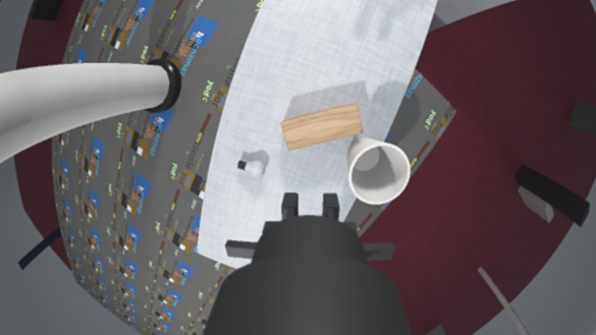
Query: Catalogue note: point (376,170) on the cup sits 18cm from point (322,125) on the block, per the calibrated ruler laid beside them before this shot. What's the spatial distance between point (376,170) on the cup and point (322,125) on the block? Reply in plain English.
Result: The 3D distance between point (376,170) on the cup and point (322,125) on the block comes to 18cm.
